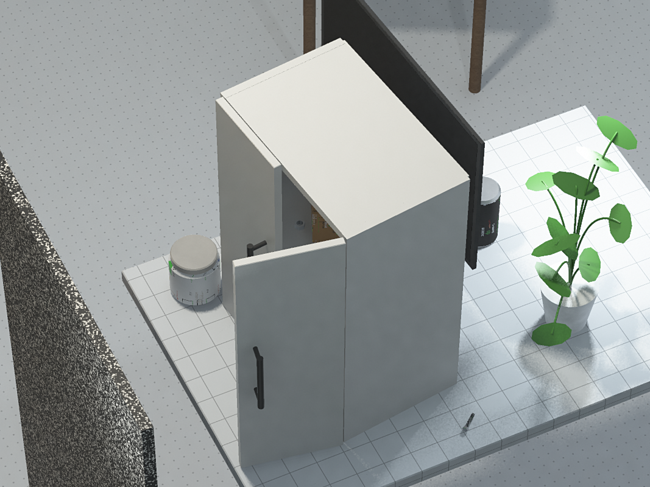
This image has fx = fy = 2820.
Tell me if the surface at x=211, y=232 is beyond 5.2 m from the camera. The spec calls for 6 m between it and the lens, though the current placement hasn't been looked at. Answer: yes
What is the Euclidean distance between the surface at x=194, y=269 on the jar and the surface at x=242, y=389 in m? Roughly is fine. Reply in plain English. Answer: Looks like 0.4 m.
